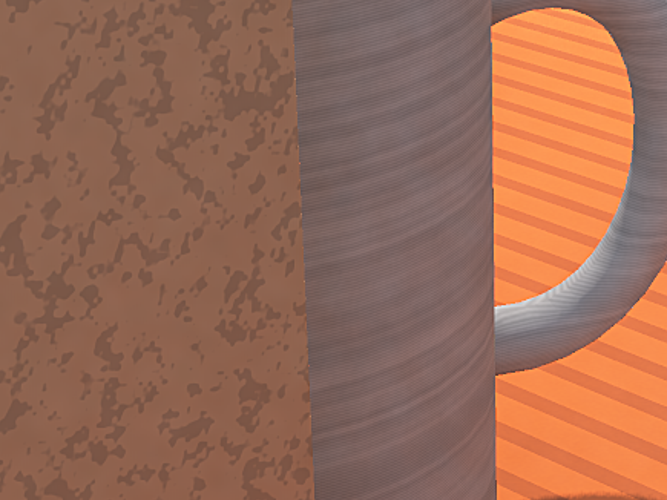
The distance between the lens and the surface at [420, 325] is 0.282 m.
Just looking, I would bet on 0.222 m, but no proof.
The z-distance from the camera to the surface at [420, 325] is 0.282 m.
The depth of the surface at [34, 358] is 0.2 m.
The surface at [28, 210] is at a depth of 0.194 m.
